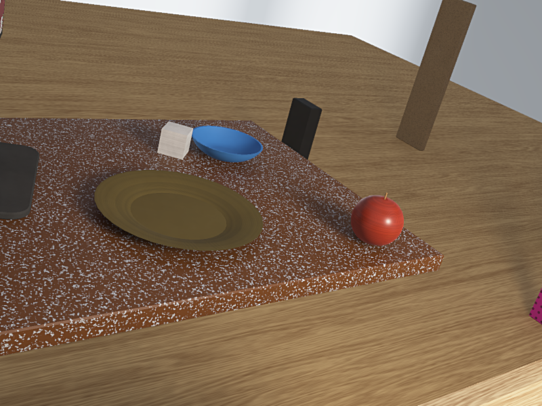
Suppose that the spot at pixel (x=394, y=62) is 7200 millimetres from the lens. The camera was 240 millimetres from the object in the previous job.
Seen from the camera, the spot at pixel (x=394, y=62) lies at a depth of 7200 millimetres.
